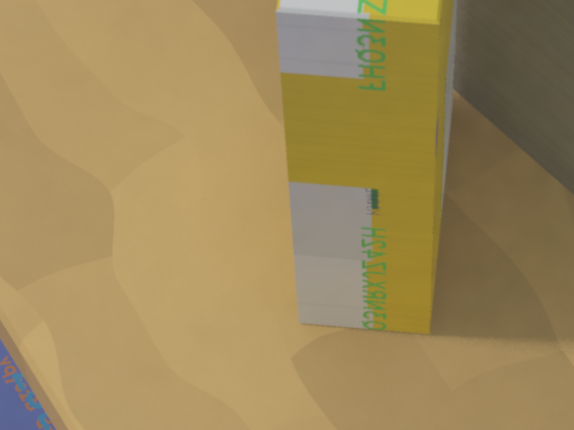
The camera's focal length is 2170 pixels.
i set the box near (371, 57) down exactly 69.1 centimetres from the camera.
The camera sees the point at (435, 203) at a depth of 78.5 centimetres.
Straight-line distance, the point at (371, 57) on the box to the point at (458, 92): 21.6 centimetres.
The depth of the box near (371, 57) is 69.1 centimetres.
